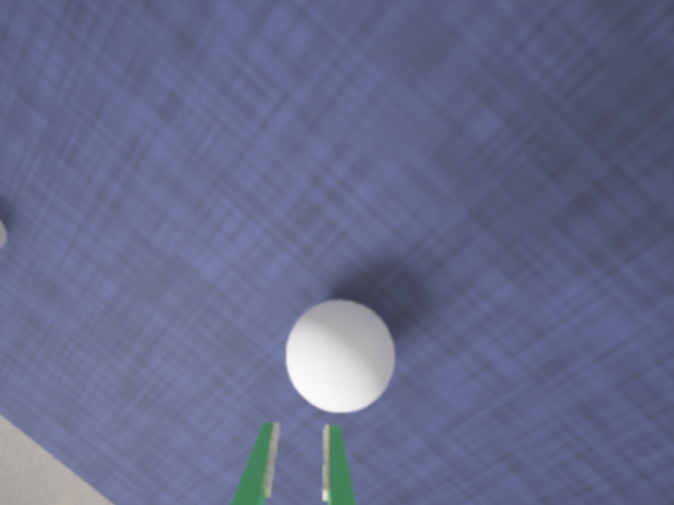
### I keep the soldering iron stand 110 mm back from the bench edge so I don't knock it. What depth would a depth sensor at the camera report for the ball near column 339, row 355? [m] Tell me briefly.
Around 0.124 metres.

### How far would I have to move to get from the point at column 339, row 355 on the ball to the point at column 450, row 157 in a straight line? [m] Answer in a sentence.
I get 0.082 metres.

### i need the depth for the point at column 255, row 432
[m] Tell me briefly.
0.194 metres, roughly.

